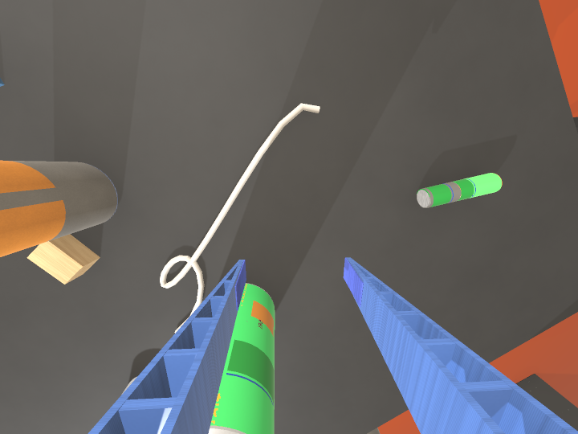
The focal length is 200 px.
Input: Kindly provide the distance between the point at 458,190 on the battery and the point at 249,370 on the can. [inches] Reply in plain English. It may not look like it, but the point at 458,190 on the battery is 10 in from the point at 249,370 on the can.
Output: Measured point to point, the point at 458,190 on the battery and the point at 249,370 on the can are 10 in apart.
